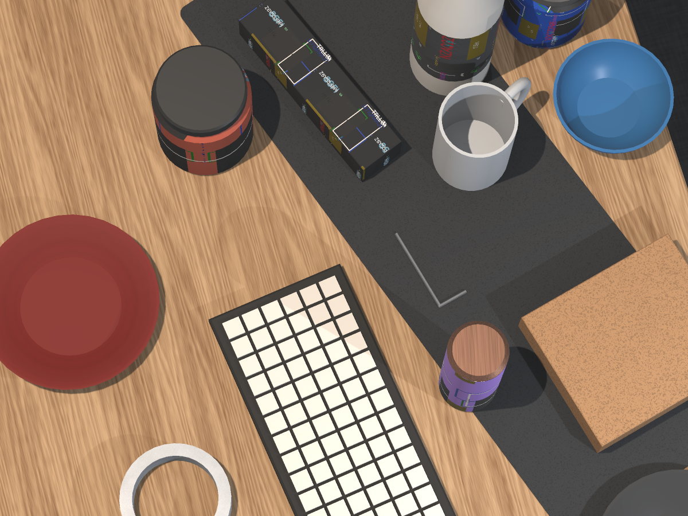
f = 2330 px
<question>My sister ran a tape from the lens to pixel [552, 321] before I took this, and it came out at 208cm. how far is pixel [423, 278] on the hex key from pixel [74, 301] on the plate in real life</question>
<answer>32cm.</answer>
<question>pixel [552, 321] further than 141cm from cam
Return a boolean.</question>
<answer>True</answer>
